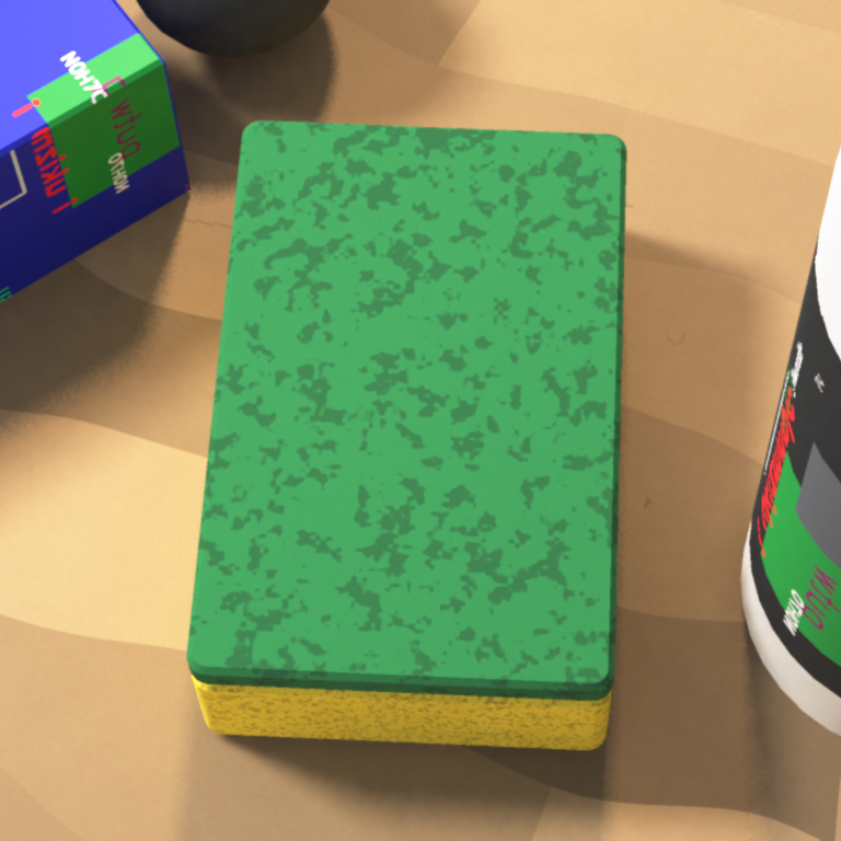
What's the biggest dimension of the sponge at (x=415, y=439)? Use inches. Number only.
4
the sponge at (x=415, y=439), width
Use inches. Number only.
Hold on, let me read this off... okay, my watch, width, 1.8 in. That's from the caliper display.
2.5
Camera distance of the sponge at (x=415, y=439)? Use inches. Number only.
15.1
